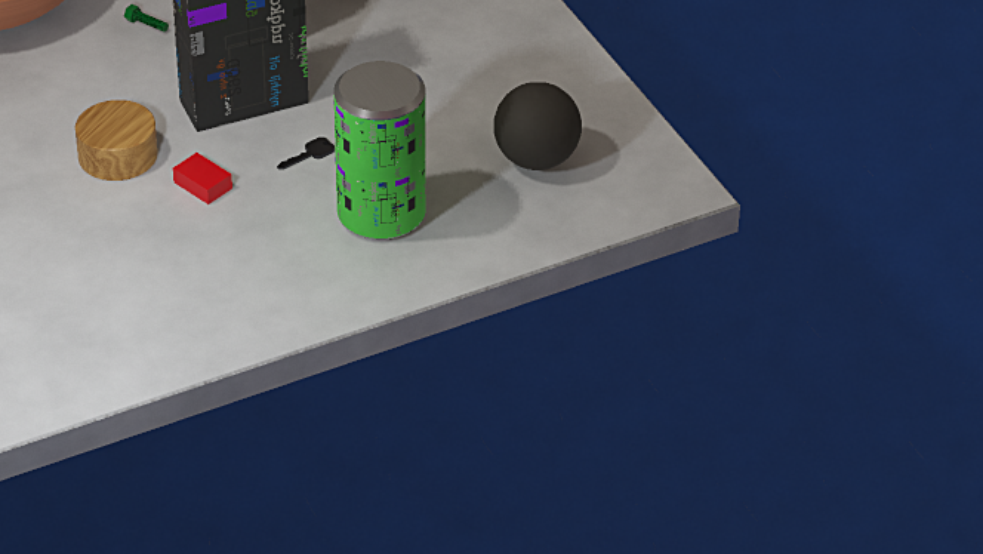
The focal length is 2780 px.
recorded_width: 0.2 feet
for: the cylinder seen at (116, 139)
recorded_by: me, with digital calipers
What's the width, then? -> 0.2 feet
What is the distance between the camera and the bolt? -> 7.5 feet
